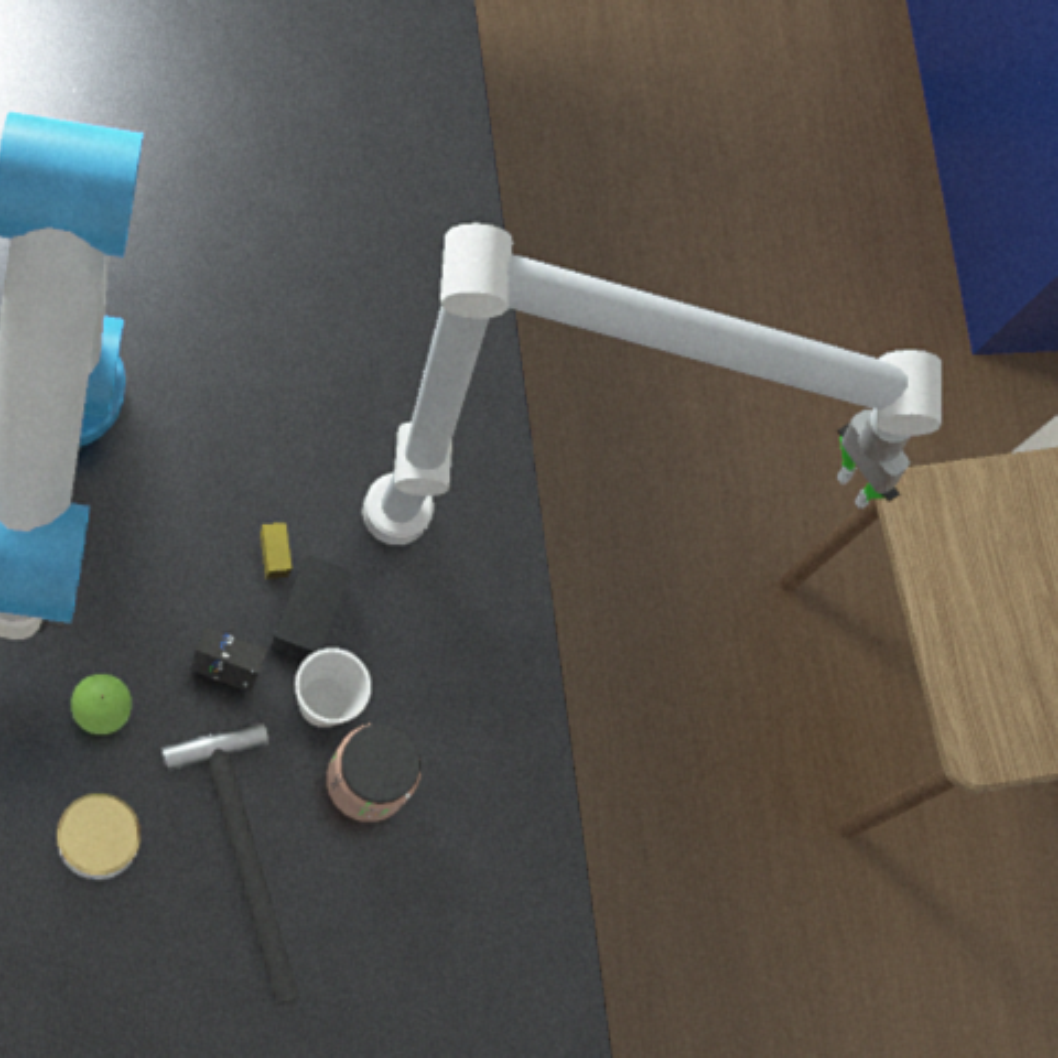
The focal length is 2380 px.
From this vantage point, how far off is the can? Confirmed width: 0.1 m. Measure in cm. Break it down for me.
Physical size = 10.0 cm (from the question)
Endpoints: (58, 836), (139, 836)
Size in the image = 139 - 58 = 81 px
Depth = focal length · physical size / size in the image = 2380 · 10.0 / 81 = 293.8 cm
